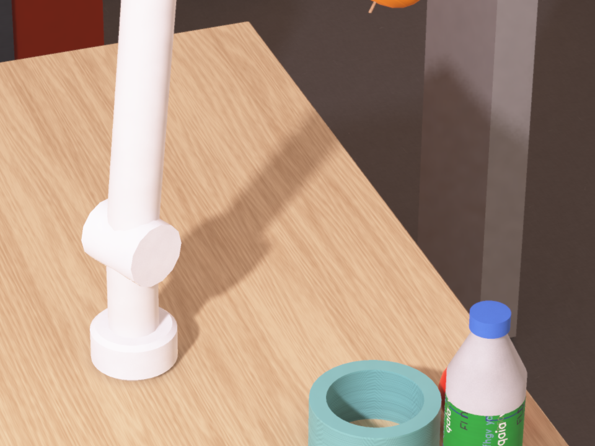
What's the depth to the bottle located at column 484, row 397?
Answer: 1.95 meters.
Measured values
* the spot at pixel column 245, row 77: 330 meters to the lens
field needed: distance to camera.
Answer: About 2.6 meters, going by the photo. Is 330 meters a typo?
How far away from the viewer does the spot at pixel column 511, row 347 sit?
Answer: 1.96 meters.
